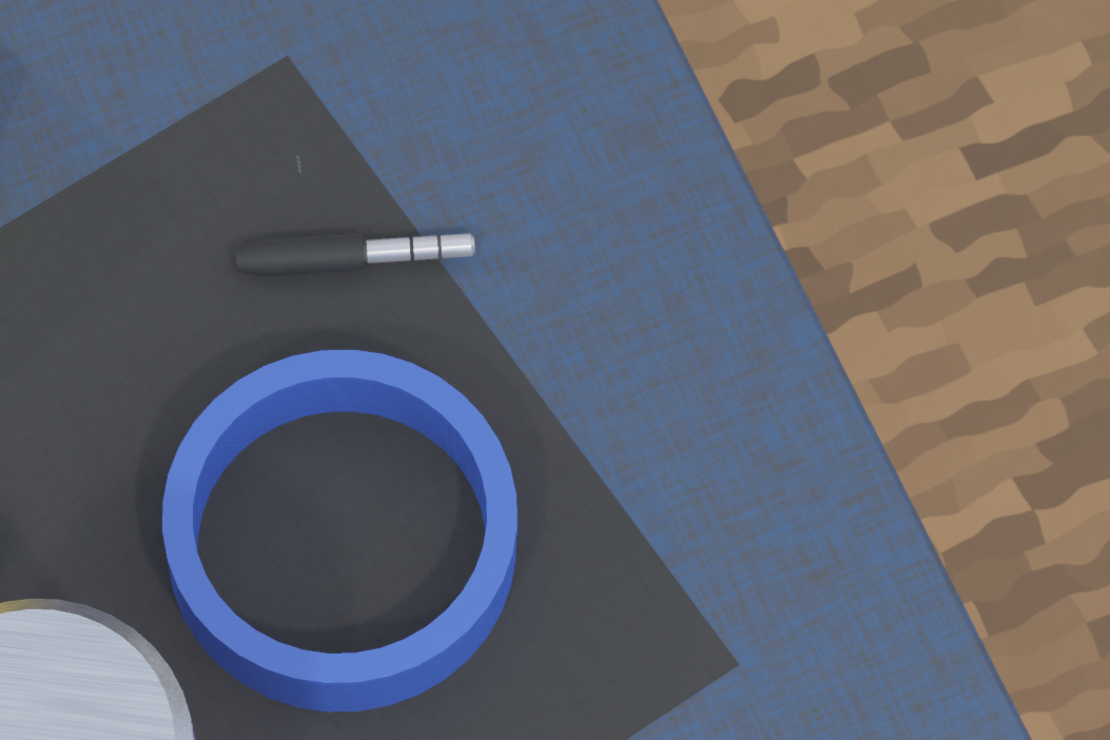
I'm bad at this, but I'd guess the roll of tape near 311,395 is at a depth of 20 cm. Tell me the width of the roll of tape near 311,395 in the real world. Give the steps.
Depth ≈ 105.0 cm
Endpoints: (162, 530), (517, 530)
Size in the image = 517 - 162 = 355 px
Focal length ≈ 4080 px
Actual size = depth × size in the image / focal length = 105.0 × 355 / 4080 = 9.1 cm
